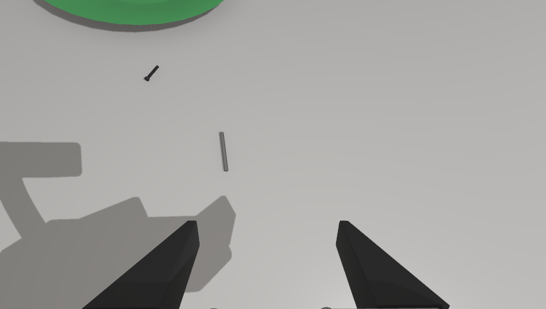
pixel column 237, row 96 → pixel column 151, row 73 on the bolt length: 9 cm.
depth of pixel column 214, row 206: 21 cm.
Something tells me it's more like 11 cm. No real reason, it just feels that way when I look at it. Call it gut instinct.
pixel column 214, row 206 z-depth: 21 cm.
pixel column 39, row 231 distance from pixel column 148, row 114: 12 cm.
